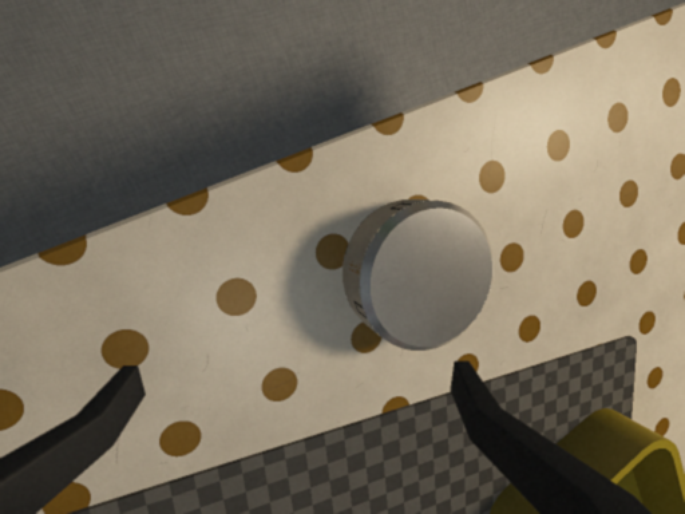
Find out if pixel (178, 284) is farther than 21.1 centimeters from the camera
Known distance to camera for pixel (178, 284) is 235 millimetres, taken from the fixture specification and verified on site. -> yep
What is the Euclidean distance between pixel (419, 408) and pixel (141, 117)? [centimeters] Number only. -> 124.3
